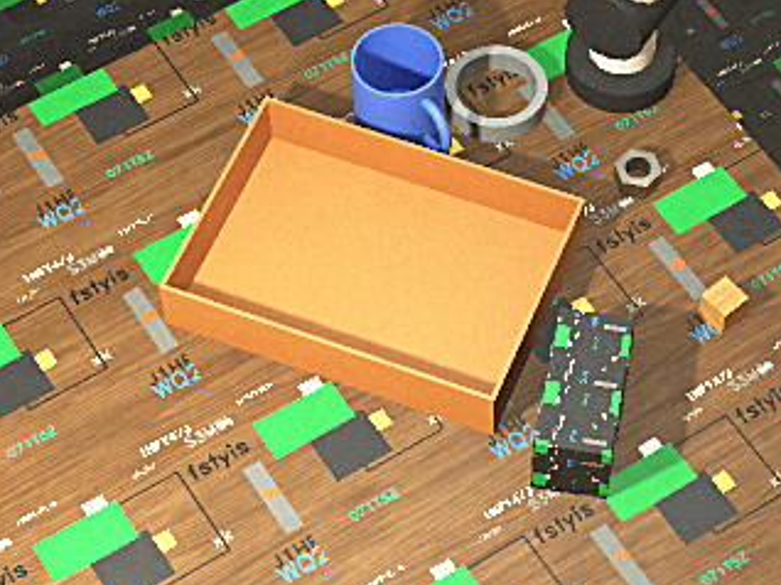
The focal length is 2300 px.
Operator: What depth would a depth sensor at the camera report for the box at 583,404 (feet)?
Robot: 6.2 feet.
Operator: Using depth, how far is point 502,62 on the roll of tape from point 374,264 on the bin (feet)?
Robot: 0.8 feet.
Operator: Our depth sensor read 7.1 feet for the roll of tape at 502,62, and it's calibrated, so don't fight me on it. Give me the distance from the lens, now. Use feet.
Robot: 7.1 feet.
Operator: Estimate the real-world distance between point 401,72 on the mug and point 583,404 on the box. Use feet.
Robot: 1.4 feet.
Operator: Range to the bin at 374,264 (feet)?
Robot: 6.7 feet.
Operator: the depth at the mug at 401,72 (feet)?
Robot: 7 feet.
